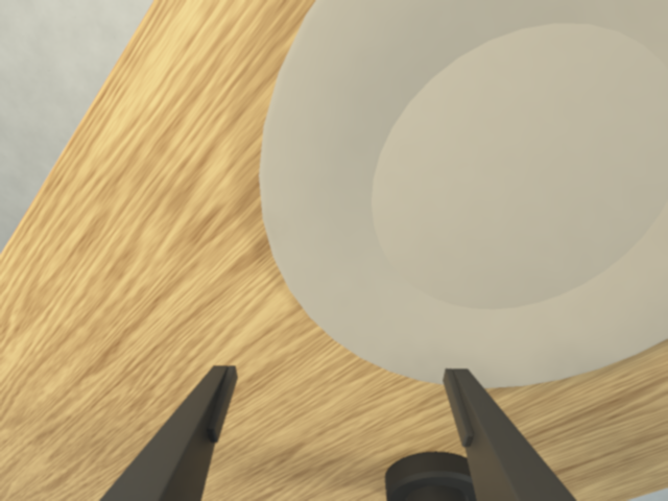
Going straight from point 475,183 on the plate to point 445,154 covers 2.3 cm.
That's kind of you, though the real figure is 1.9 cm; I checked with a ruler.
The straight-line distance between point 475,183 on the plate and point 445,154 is 1.9 cm.
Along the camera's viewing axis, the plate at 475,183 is 15.2 cm out.
